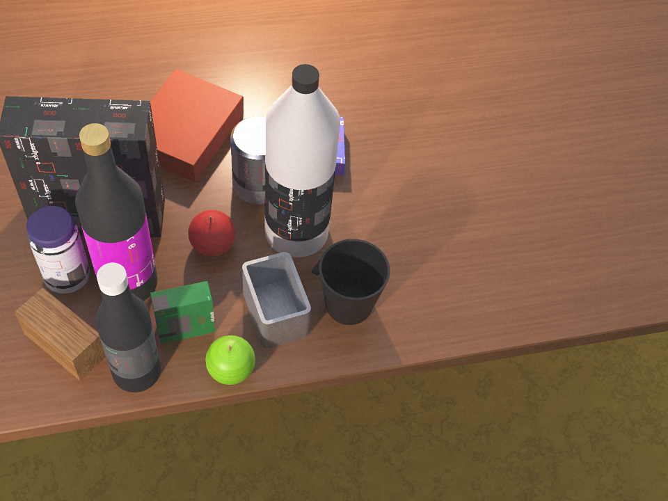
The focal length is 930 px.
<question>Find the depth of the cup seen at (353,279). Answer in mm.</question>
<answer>That's 1235 mm.</answer>
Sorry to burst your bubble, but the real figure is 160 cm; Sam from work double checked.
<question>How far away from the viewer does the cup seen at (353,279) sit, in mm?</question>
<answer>The camera is 1600 mm from the cup seen at (353,279).</answer>
